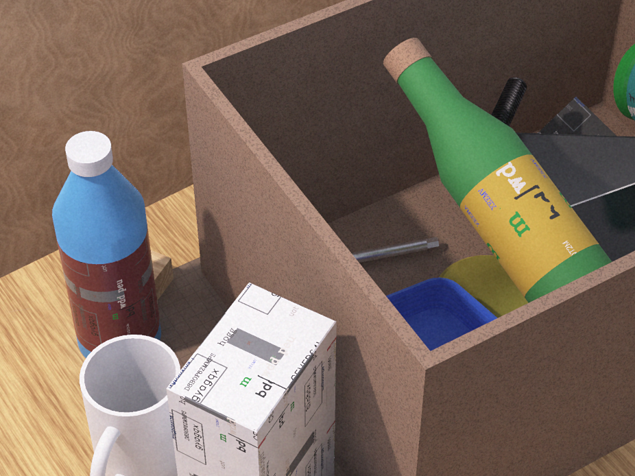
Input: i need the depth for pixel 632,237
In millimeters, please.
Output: ~1037 mm
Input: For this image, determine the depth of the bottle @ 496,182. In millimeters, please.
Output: ~969 mm
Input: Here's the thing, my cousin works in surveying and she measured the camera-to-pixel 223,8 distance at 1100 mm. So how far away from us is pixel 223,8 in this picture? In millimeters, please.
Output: 1100 mm
